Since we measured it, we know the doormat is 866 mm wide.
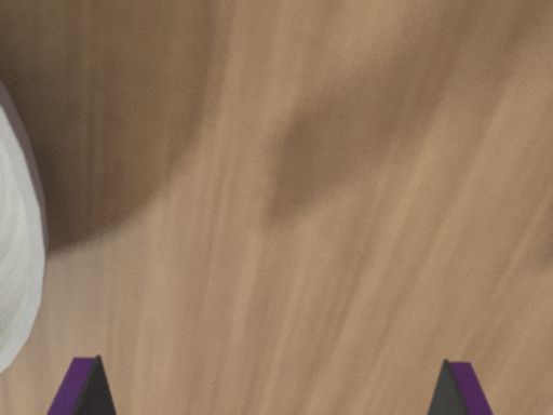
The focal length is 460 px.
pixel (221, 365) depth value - 147 mm
